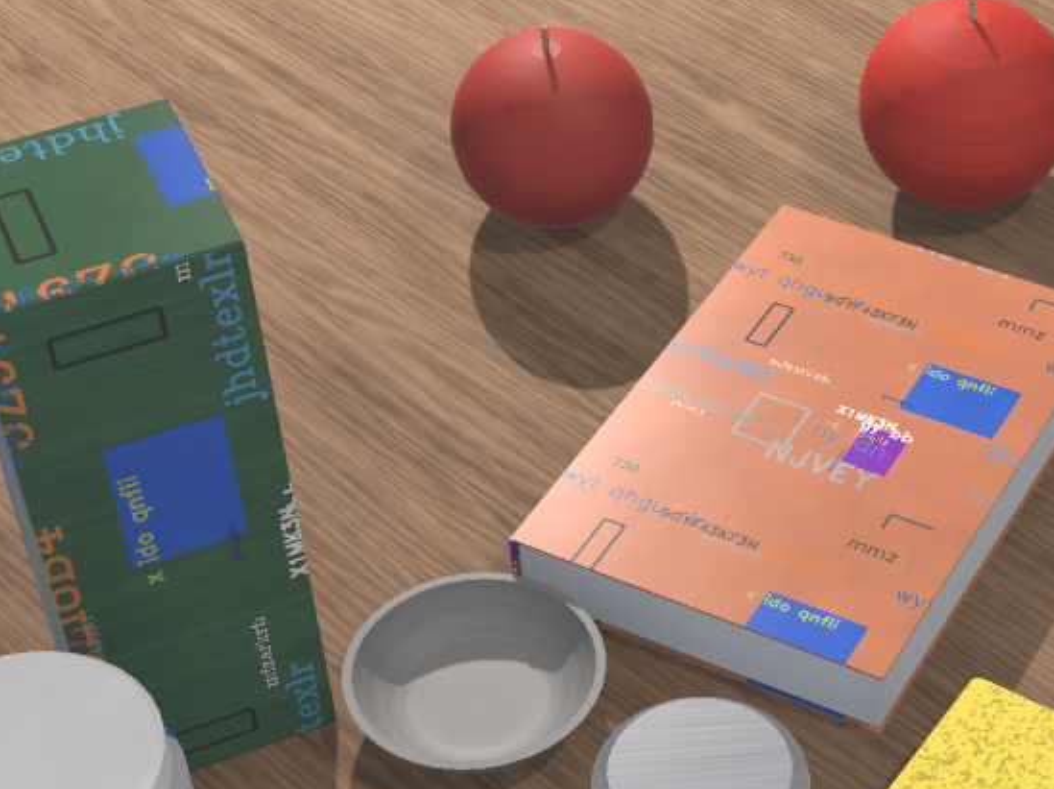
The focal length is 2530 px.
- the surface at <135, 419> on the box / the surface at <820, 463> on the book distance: 9.7 in.
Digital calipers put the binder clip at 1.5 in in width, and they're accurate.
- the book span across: 5.4 in.
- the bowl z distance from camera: 31.9 in.
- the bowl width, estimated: 3.2 in.
